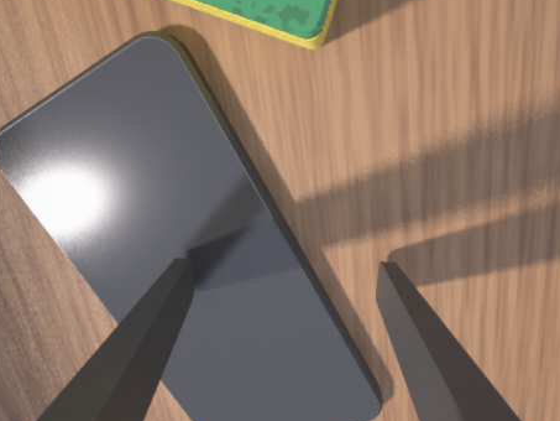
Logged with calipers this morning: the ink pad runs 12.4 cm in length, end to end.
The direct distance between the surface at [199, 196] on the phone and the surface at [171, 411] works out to 10.2 cm.
